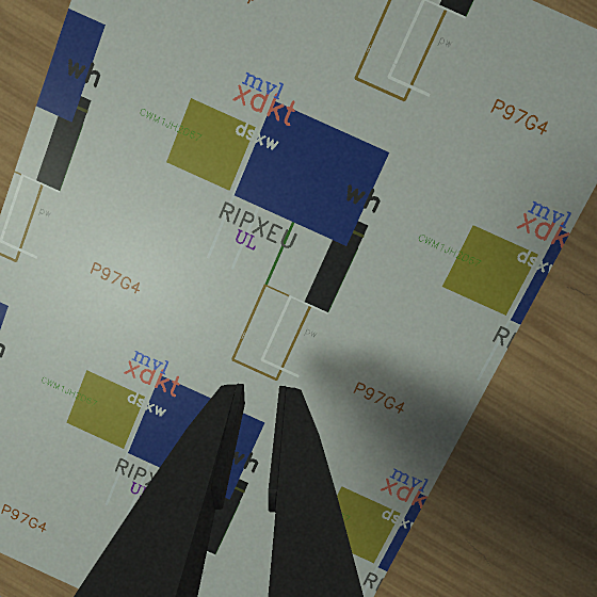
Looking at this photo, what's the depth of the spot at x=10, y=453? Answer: The camera is 15.2 centimeters from the spot at x=10, y=453.
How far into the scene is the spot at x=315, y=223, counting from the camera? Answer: Close to 13.5 centimeters.
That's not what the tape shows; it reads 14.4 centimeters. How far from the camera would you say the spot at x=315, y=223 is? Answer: I'll go with the given 14.4 centimeters.
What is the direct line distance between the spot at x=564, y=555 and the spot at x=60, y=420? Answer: Straight line: 23.8 centimeters.
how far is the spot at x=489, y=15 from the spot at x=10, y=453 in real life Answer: I get 28.1 centimeters.
